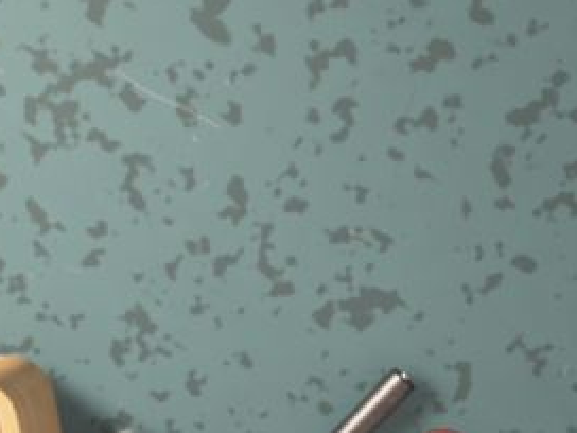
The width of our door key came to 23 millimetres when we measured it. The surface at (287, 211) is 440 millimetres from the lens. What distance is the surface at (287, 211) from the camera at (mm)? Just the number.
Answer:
440
